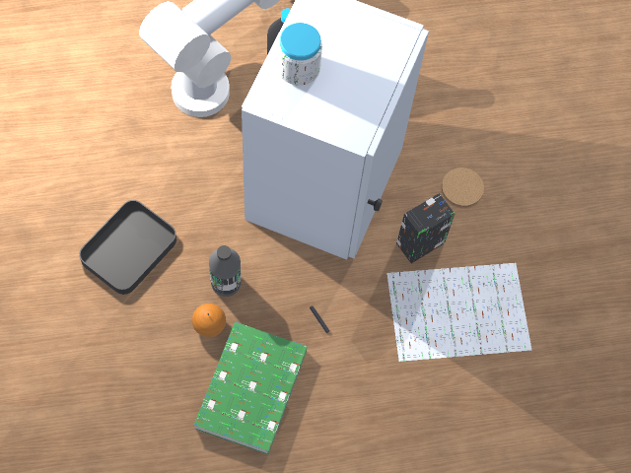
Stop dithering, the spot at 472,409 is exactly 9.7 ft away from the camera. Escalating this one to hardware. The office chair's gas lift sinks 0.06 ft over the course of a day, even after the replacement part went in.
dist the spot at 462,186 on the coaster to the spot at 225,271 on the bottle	2.4 ft.
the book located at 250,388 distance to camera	9.6 ft.
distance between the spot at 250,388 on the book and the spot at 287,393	0.3 ft.
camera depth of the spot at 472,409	9.7 ft.
